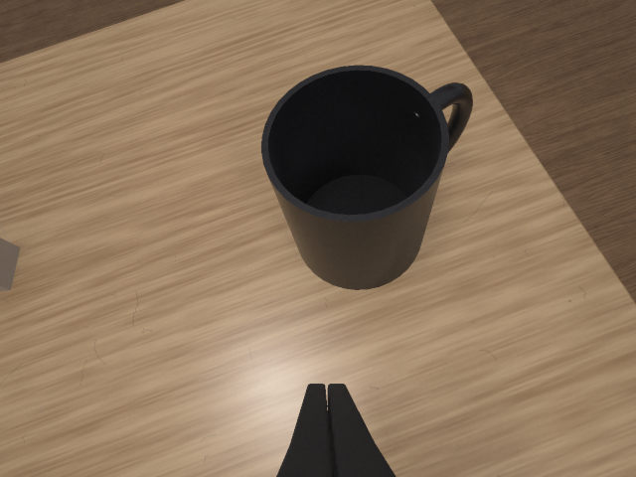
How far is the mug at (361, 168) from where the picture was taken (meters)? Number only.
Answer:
0.272
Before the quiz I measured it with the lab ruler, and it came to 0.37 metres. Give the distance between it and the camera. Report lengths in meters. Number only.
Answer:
0.37
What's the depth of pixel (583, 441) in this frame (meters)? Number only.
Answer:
0.288
